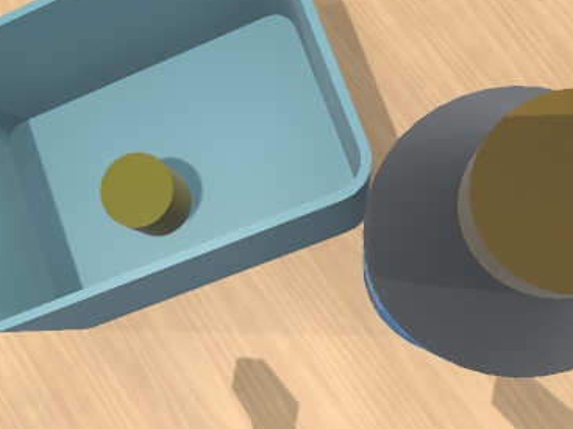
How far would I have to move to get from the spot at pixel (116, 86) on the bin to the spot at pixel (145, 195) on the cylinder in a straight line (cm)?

approximately 5.8 centimeters

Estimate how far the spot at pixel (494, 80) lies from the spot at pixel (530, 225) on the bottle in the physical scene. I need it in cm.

approximately 16.8 centimeters

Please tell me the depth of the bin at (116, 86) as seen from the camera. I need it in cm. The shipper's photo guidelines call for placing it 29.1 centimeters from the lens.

approximately 27.6 centimeters

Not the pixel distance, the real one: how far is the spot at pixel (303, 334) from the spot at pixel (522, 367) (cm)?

approximately 12.1 centimeters

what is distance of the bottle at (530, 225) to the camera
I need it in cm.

approximately 10.8 centimeters

